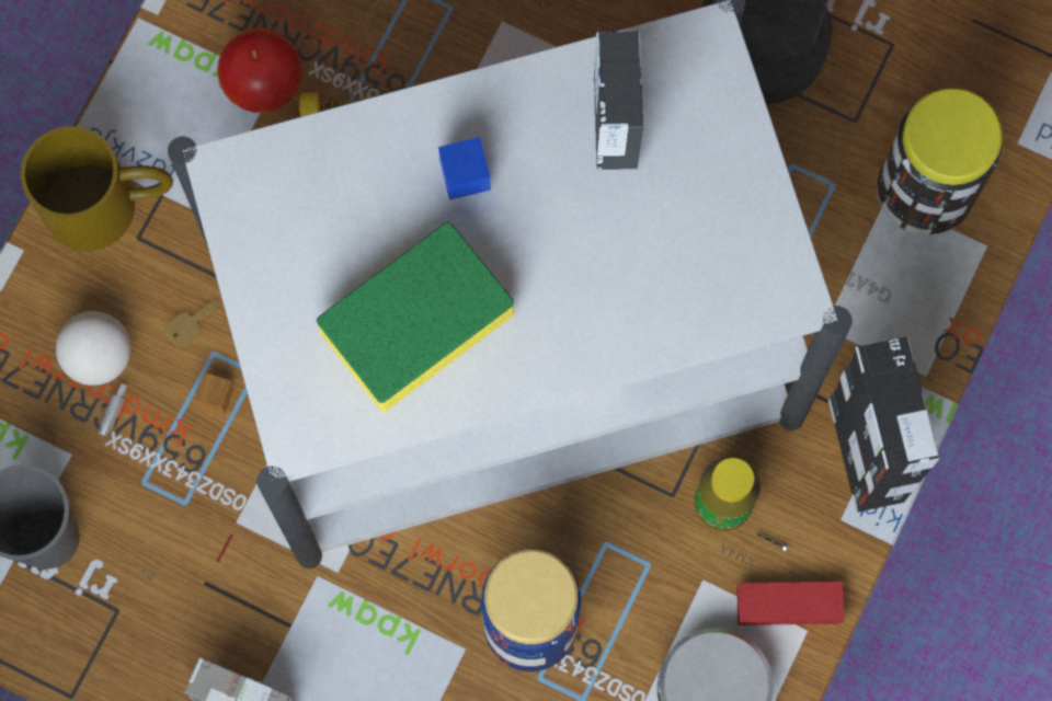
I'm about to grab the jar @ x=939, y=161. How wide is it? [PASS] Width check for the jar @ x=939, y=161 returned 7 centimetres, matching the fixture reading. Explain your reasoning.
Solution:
Real span = 7.0 cm (your figure)
So the width is 7.0 cm.
